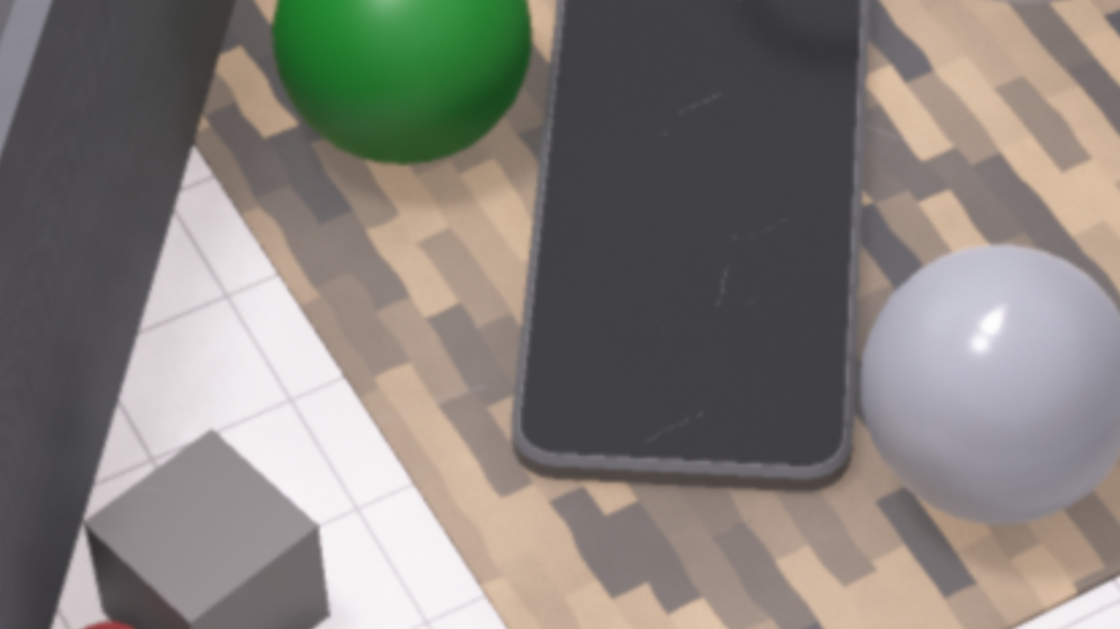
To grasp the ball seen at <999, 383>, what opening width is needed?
0.06 m
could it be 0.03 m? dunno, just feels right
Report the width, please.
0.06 m
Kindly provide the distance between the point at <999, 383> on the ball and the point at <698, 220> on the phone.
0.1 m
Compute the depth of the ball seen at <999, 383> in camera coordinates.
0.73 m
